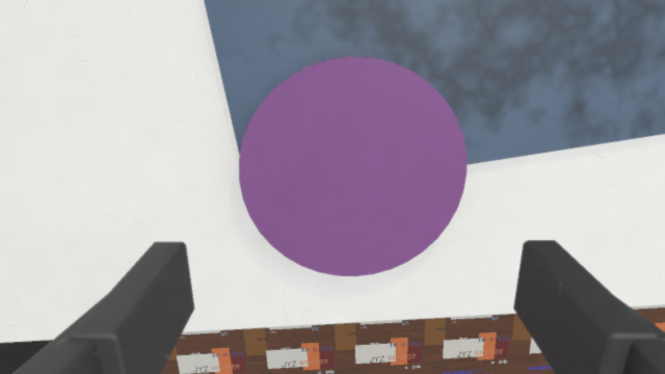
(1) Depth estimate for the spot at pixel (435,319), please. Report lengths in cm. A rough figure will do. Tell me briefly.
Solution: About 124 centimetres from the camera.
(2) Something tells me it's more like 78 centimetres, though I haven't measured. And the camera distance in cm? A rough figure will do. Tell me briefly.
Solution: Maybe 124 centimetres.
